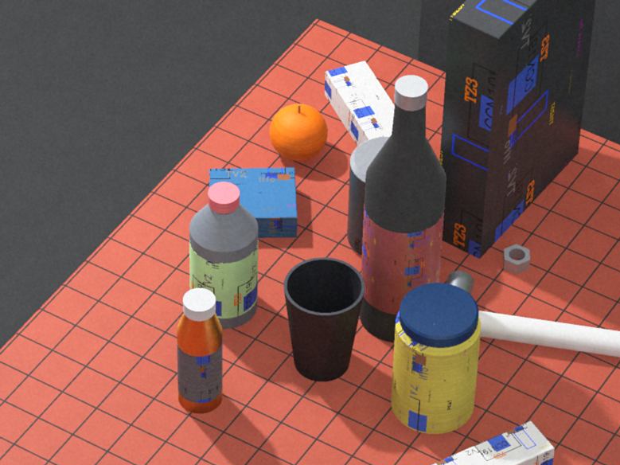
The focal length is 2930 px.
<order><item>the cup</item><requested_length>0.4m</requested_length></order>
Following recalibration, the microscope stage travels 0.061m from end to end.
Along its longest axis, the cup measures 0.12m.
